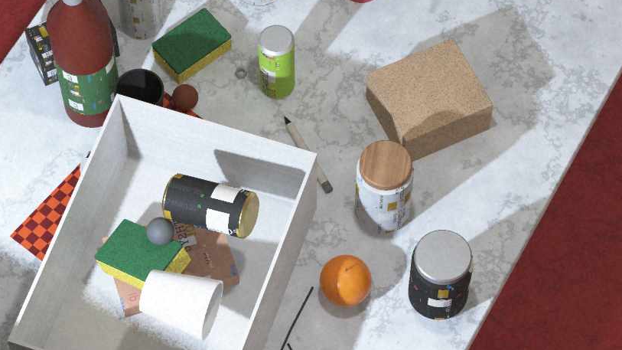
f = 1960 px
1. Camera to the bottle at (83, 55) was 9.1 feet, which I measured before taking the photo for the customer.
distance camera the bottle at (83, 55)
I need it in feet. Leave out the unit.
9.1
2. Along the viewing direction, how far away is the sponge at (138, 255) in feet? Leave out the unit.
9.1
